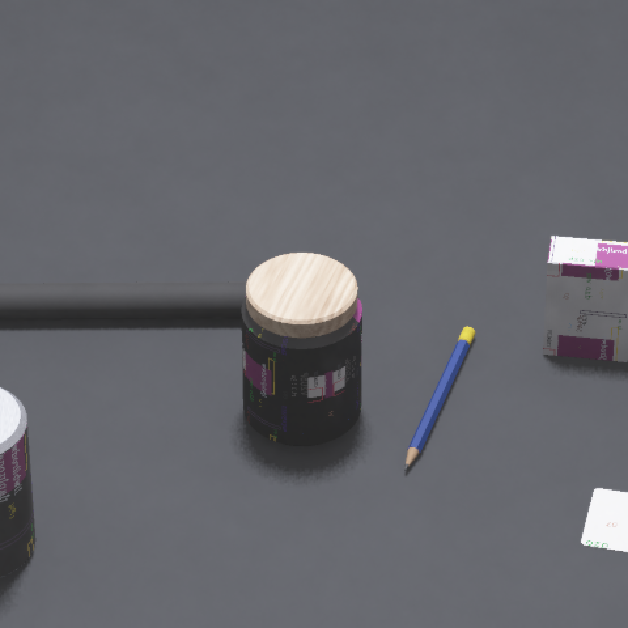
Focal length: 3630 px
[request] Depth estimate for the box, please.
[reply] It's 2.4 m away.
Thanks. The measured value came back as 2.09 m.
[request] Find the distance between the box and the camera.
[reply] It's 2.09 m.
